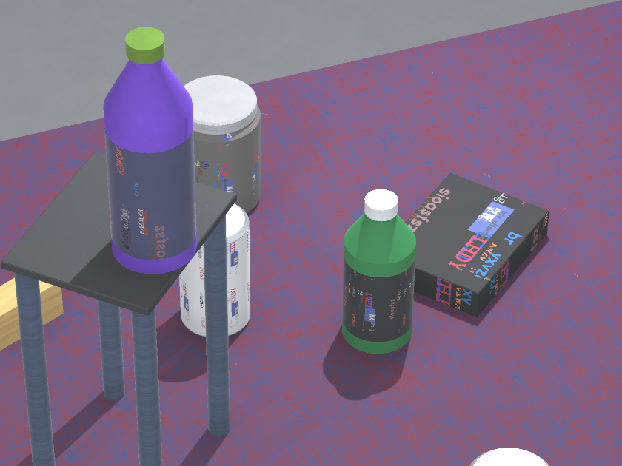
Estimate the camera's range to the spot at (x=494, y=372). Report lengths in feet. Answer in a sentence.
The z-distance from the camera to the spot at (x=494, y=372) is 7.4 feet.
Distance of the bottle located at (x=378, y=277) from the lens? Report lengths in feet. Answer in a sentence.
The depth of the bottle located at (x=378, y=277) is 7.2 feet.
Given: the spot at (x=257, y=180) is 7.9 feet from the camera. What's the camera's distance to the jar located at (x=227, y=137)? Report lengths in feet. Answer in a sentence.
The camera sees the jar located at (x=227, y=137) at a depth of 7.7 feet.
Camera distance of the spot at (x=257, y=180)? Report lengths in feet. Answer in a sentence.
The depth of the spot at (x=257, y=180) is 7.9 feet.
